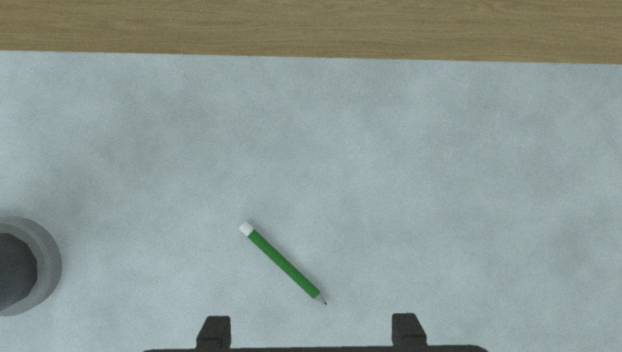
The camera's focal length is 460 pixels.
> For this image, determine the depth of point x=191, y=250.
The depth is 43.3 cm.
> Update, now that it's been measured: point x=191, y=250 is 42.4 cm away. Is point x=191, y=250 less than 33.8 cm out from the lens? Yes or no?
No.
